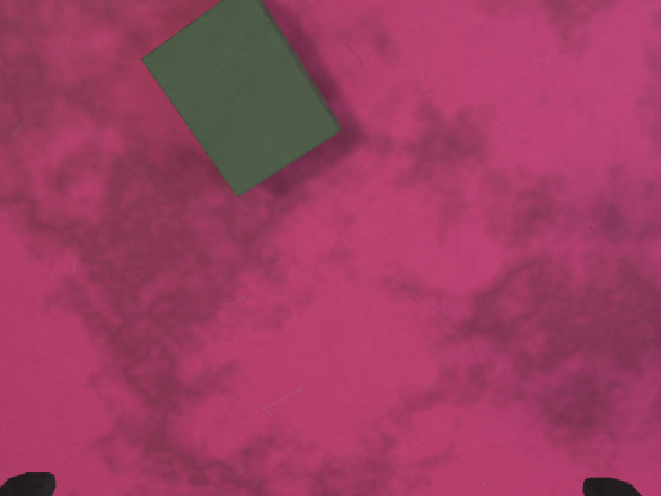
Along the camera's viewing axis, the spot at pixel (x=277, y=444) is 33 cm out.
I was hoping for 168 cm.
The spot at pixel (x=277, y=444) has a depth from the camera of 33 cm.
